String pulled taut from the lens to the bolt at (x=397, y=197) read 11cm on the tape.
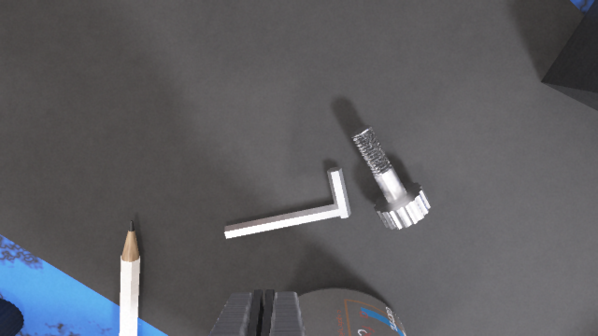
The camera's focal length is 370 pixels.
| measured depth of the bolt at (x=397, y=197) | 11cm. |
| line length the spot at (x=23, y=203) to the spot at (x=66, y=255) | 2cm. |
